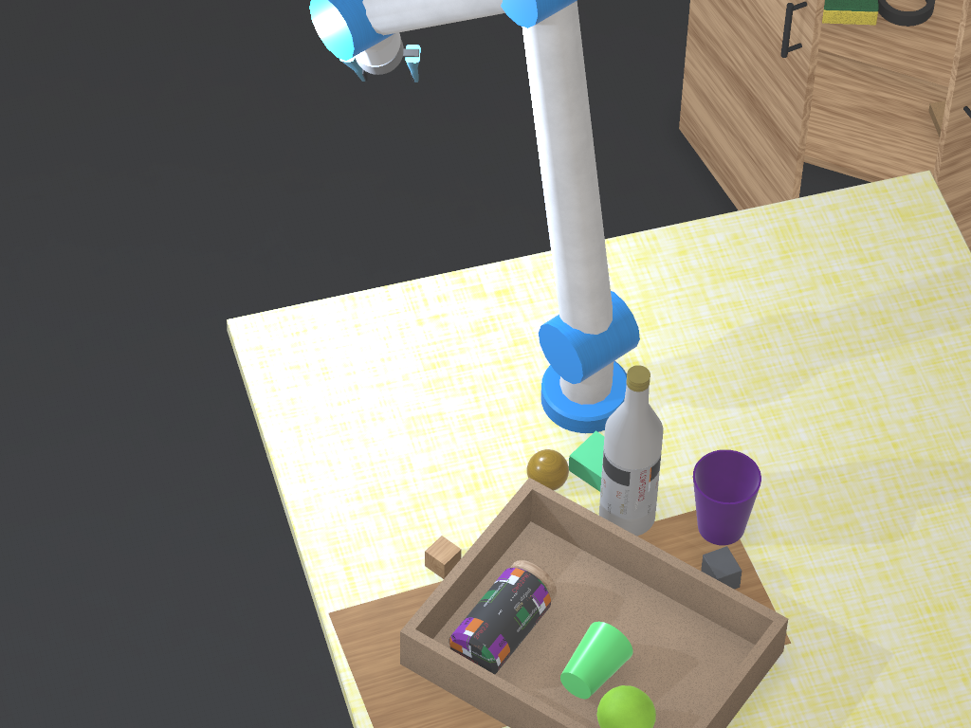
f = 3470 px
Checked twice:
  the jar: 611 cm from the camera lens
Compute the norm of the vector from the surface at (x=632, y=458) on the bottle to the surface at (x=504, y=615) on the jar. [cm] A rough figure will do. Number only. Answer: 36
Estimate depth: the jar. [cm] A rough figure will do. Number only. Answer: 611
